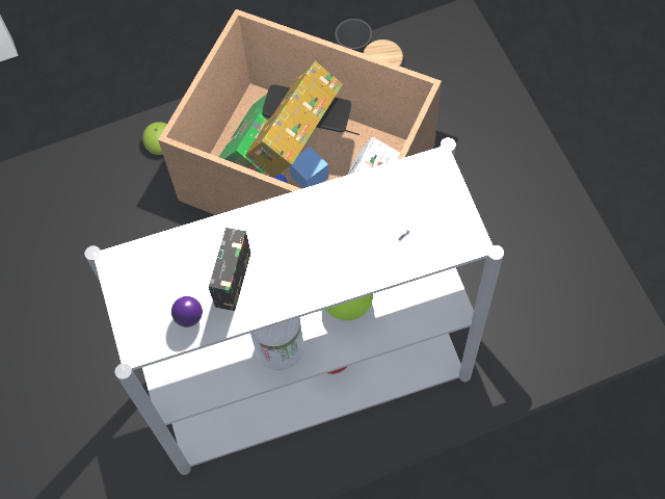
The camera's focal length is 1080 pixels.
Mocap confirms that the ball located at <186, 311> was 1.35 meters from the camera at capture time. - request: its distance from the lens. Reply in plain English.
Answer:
The distance from the camera to the ball located at <186, 311> is 1.35 meters.
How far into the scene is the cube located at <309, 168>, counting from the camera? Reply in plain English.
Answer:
Seen from the camera, the cube located at <309, 168> lies at a depth of 1.99 meters.
